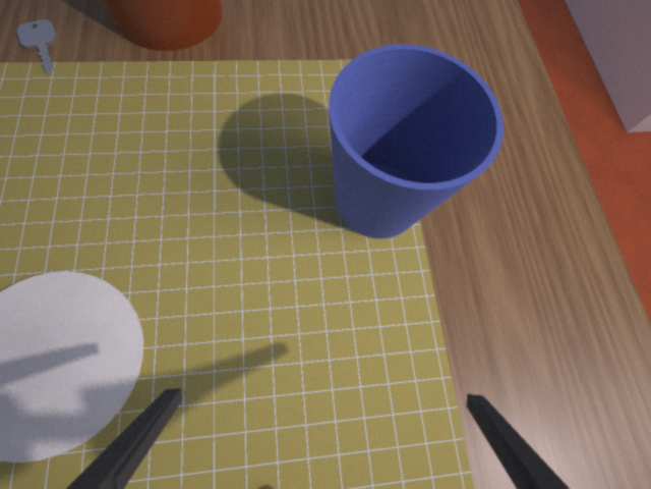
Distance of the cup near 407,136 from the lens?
23 cm
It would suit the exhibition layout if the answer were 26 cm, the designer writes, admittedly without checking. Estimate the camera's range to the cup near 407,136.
23 cm
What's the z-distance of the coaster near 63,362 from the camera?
20 cm
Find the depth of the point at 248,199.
24 cm
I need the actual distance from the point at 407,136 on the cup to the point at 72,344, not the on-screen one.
22 cm
